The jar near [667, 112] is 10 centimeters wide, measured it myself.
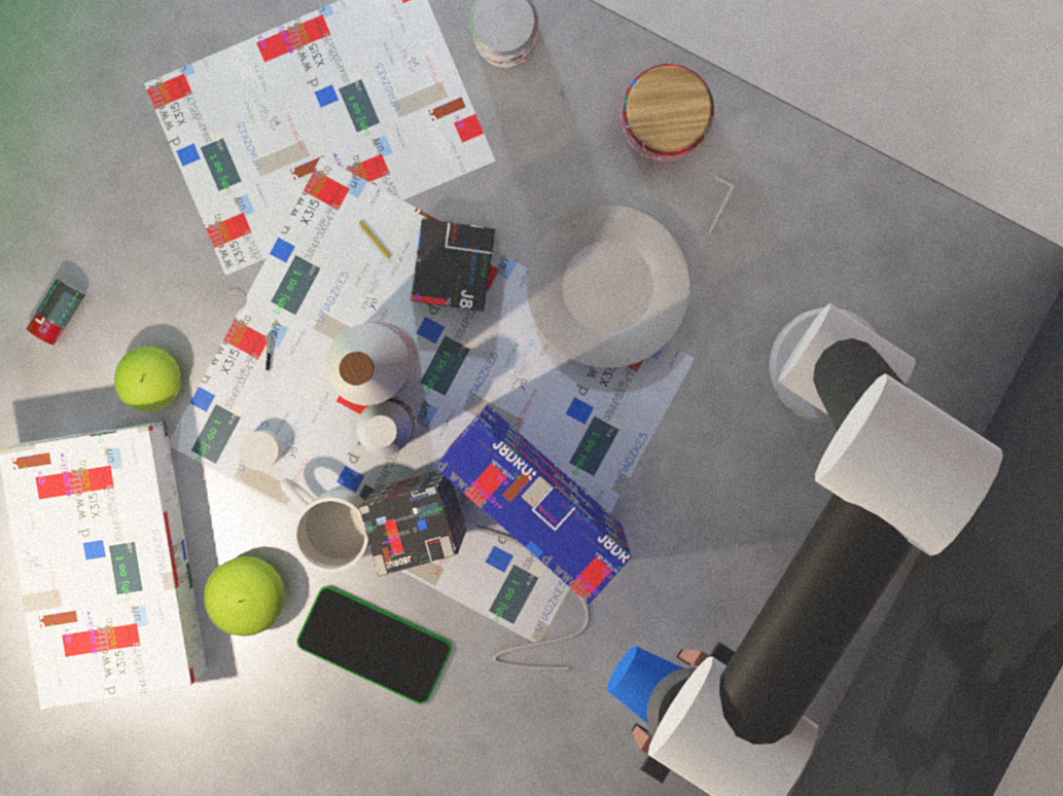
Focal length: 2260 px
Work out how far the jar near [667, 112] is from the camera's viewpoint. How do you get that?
Actual size = 10.0 cm, as given
Edges: (631, 146), (700, 77)
Apparent size = √((700 − 631)² + (146 − 77)²) = 98 px
Depth = focal length × actual size / apparent size = 2260 × 10.0 / 98 = 230.6 cm
